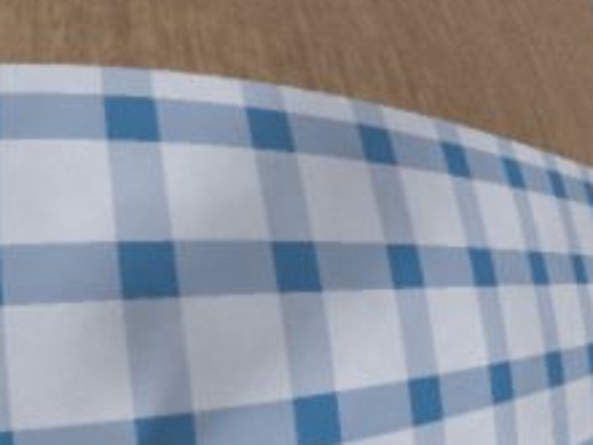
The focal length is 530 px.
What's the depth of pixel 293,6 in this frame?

~172.9 centimeters

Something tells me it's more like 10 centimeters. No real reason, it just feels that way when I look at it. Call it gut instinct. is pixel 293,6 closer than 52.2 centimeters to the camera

no

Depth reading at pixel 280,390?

~16.1 centimeters

